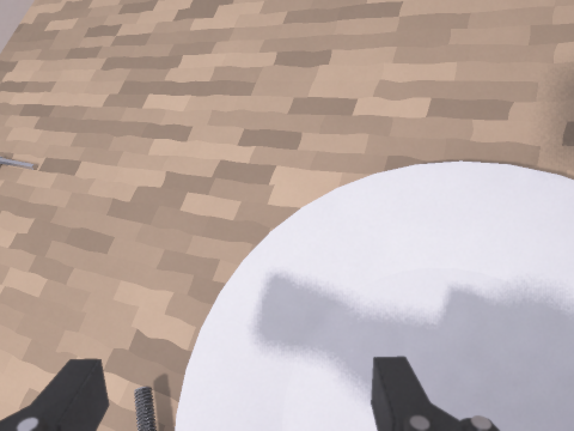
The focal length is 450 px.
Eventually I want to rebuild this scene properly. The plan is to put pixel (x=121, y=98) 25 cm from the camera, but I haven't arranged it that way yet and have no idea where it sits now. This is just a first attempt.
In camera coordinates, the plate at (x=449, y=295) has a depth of 21.7 cm.
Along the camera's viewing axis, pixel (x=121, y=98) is 38.7 cm out.
